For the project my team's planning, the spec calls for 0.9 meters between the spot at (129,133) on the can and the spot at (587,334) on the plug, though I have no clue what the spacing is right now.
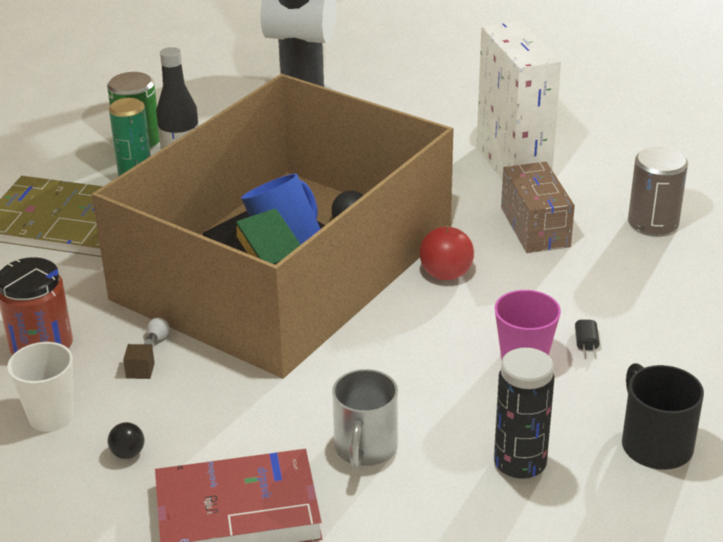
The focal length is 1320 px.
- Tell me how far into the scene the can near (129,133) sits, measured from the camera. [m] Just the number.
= 2
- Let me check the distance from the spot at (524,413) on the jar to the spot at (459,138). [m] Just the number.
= 0.8
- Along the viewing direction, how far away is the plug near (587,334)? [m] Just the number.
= 1.7
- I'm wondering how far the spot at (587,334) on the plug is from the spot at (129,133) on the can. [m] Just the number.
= 0.7
